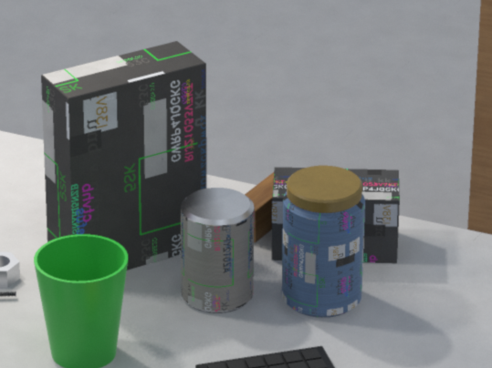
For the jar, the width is 8 cm.
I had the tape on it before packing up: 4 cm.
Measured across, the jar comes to 4 cm.
